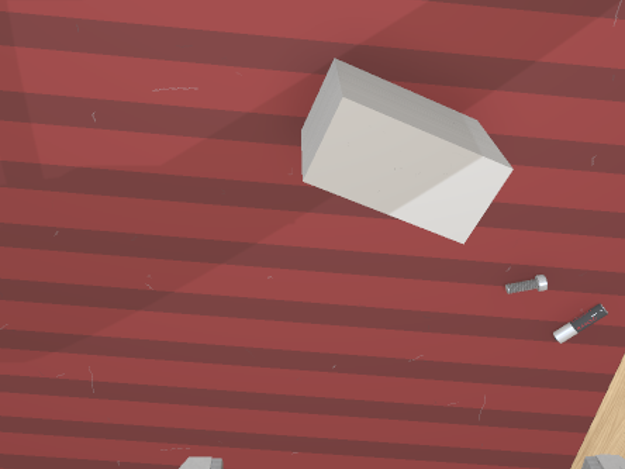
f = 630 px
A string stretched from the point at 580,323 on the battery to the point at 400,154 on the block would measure 0.257 metres.
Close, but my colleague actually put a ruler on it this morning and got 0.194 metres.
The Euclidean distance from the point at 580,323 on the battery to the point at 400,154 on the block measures 0.194 metres.
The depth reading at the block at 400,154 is 0.269 metres.
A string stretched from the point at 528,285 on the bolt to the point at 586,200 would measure 0.058 metres.
